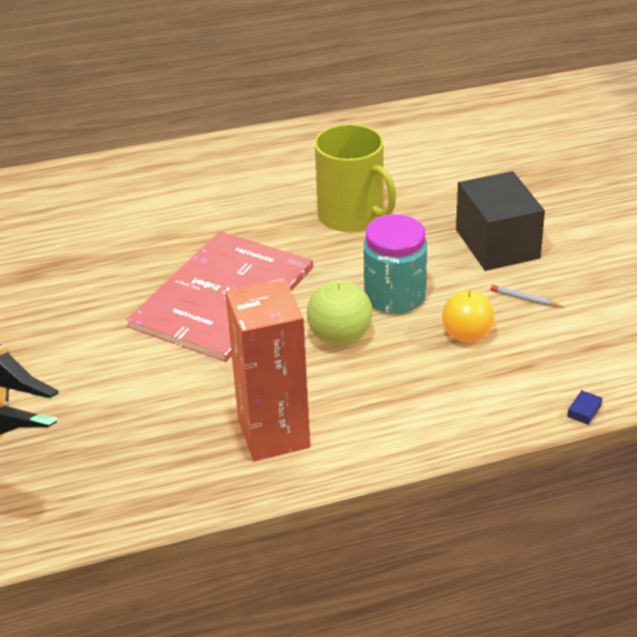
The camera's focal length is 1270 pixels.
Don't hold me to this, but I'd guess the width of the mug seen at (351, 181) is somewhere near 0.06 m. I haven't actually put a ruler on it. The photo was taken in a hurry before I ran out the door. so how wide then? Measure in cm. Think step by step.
Depth ≈ 164.5 cm
Edge pixels: (317, 179), (390, 176)
Apparent span = √((390 - 317)² + (179 - 176)²) = 73 px
Real span = depth × apparent span / focal length = 164.5 × 73 / 1270 = 9.5 cm
